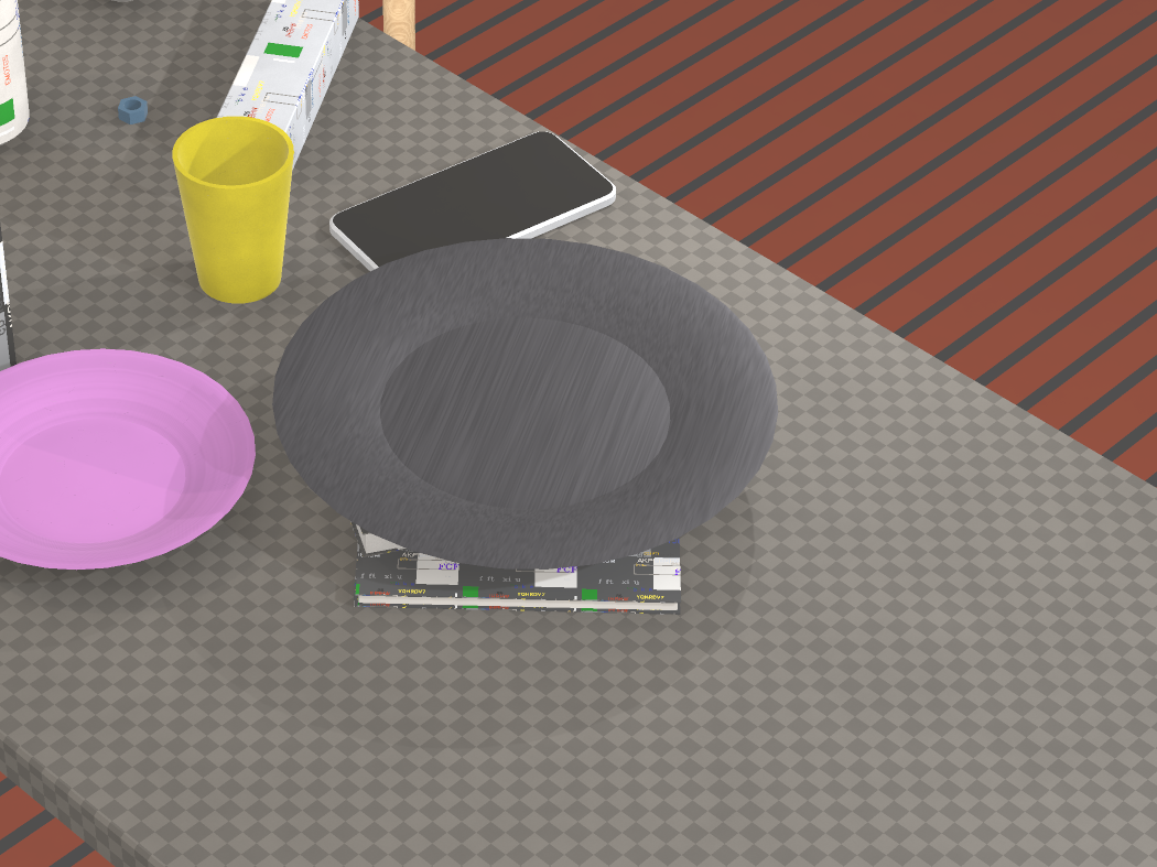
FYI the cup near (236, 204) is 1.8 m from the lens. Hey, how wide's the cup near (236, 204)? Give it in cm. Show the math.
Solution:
Depth = 180.0 cm (given)
Edges: (186, 220), (289, 198)
Apparent span = sqrt((289 - 186)**2 + (220 - 198)**2) = 105 px
Focal length ~ 3270 px
True span = depth * apparent span / focal length = 180.0 * 105 / 3270 = 5.8 cm
